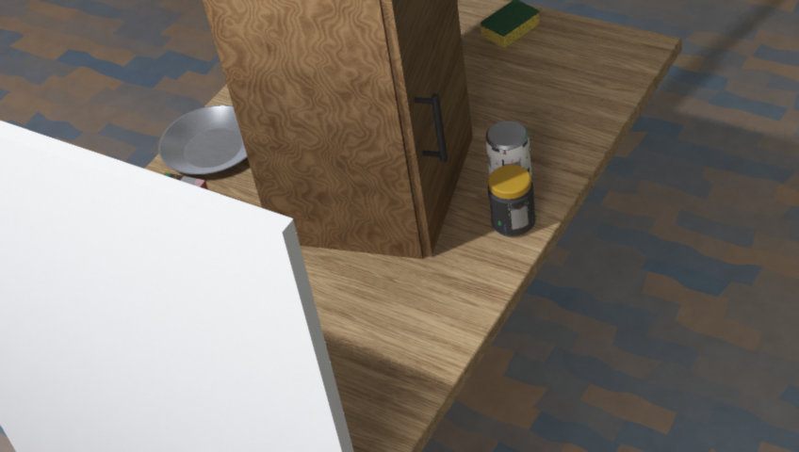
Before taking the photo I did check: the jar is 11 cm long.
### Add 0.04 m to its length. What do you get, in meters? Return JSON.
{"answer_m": 0.15}

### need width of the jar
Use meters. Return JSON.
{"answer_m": 0.07}

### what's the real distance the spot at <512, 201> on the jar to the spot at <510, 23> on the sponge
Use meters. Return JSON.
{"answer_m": 0.52}

